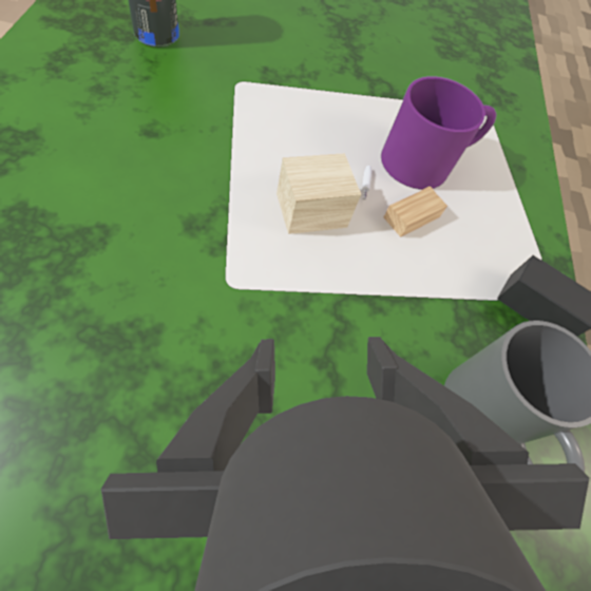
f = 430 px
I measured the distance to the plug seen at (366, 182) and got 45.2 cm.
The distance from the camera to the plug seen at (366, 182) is 45.2 cm.
